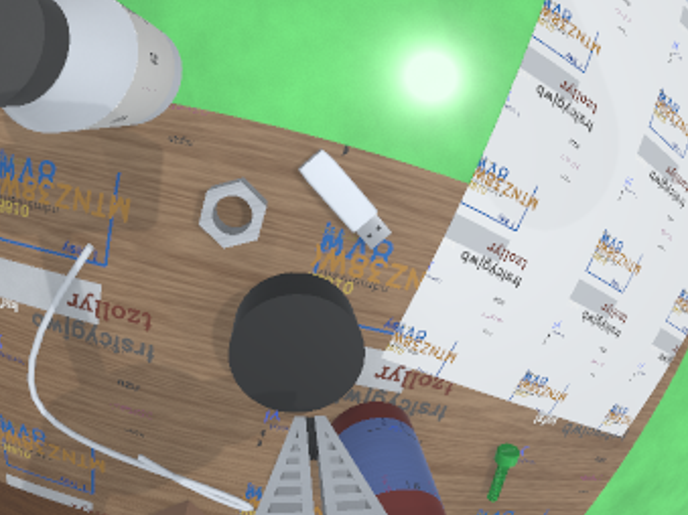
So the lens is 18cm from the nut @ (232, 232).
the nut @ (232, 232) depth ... 18cm.
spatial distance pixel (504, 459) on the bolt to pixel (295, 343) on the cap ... 15cm.
